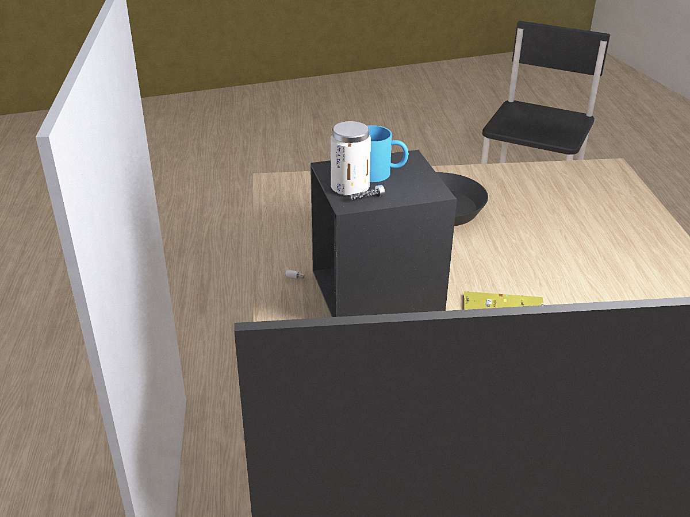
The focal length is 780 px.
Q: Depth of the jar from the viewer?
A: 5.1 ft
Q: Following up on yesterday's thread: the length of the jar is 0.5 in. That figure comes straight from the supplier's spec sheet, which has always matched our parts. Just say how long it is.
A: That 0.5 in doesn't fit this picture. I'd estimate 0.5 ft.
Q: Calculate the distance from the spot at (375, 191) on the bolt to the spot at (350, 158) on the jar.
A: 0.3 ft
